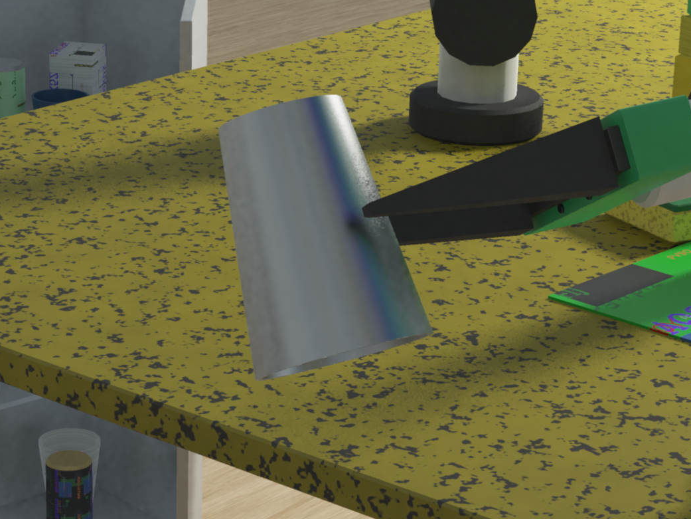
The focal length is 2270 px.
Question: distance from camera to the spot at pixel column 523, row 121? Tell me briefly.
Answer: Depth: 213.1 centimeters.

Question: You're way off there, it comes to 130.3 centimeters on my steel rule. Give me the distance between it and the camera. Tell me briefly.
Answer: From what you told me, 130.3 centimeters.

